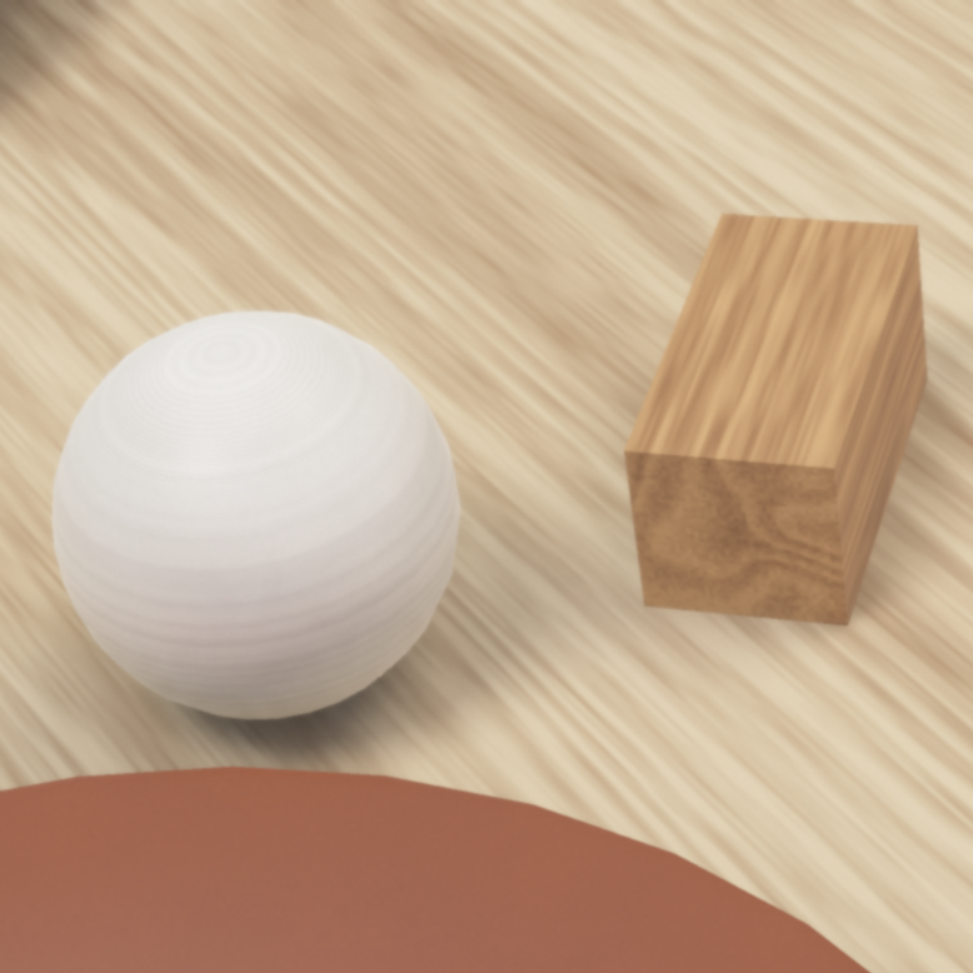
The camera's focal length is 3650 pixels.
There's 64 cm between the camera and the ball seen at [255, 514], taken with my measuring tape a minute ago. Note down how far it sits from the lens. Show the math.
Depth ≈ 64.0 cm, as given
No estimate is needed, so the answer is 64.0 cm.
